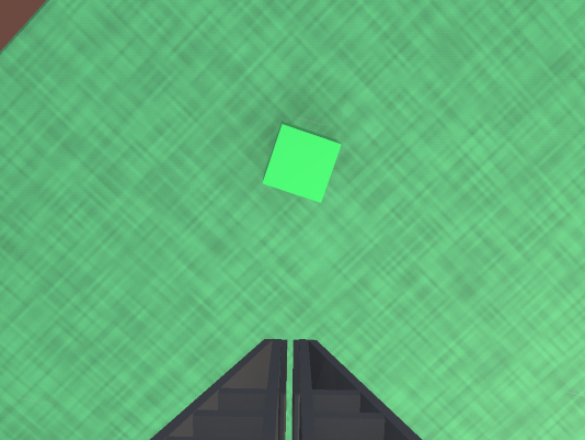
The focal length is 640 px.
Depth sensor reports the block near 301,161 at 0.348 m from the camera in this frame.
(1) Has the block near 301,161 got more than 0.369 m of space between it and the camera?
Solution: No.
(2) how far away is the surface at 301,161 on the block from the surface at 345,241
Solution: About 0.069 m.
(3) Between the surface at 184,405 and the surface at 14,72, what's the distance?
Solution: About 0.225 m.
